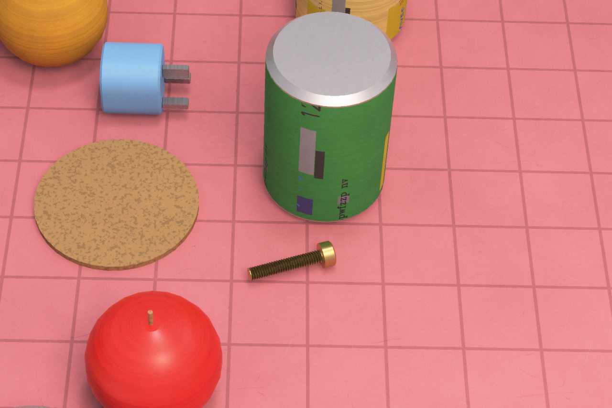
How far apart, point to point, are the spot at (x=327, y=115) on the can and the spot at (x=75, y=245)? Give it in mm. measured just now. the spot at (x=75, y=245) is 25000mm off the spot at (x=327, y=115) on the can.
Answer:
I think there's been a mix-up: it looks like 173mm, not 25000mm.
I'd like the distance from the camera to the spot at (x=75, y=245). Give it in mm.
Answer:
900mm
